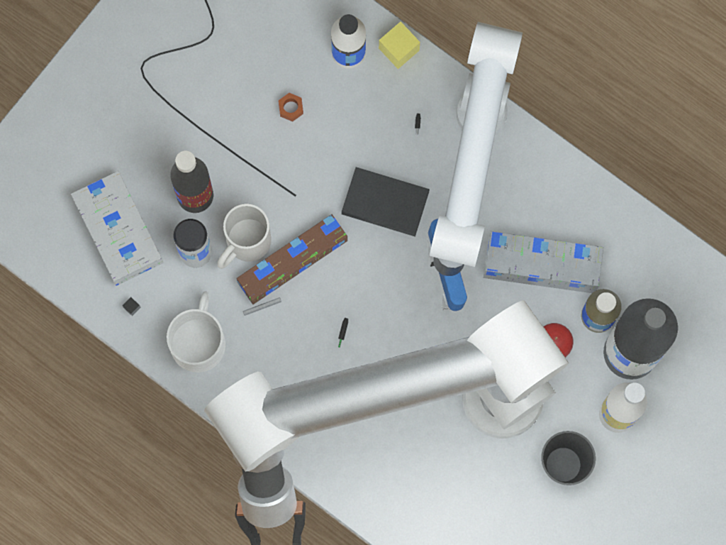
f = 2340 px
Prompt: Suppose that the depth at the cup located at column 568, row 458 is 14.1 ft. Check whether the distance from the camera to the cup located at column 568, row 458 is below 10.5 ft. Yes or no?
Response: No.

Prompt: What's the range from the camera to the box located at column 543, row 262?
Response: The camera is 14.1 ft from the box located at column 543, row 262.

